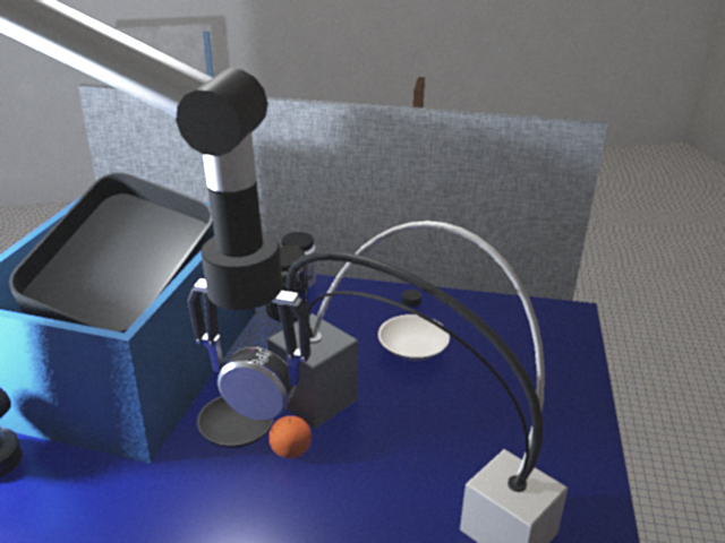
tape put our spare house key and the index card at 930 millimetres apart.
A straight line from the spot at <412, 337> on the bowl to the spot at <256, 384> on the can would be 552 millimetres long.
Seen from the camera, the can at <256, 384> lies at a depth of 831 millimetres.
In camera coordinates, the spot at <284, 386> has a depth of 829 millimetres.
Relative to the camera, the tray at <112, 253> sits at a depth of 1195 millimetres.
